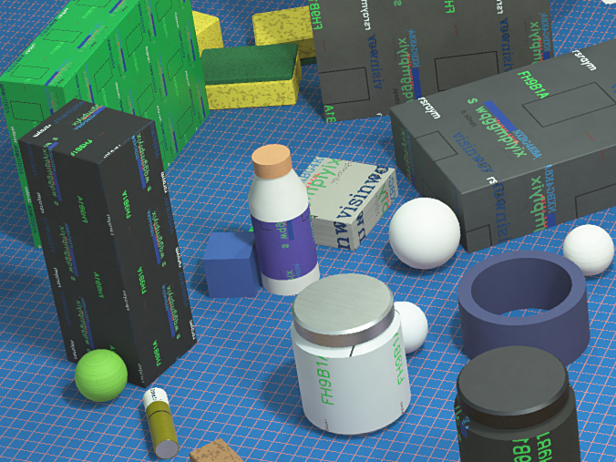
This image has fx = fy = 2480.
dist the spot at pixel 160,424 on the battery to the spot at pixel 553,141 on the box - 1.4 ft
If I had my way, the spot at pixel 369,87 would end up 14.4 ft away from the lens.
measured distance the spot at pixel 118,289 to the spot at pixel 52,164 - 0.4 ft
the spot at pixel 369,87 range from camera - 7.1 ft
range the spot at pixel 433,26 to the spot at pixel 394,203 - 0.6 ft
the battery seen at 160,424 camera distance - 6 ft
